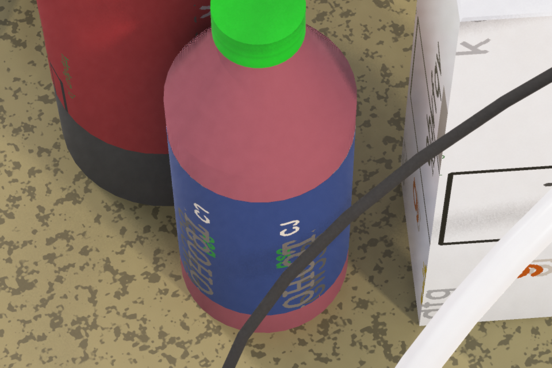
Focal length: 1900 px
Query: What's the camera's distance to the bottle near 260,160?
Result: 61.9cm
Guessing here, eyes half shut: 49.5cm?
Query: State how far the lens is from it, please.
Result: 61.9cm
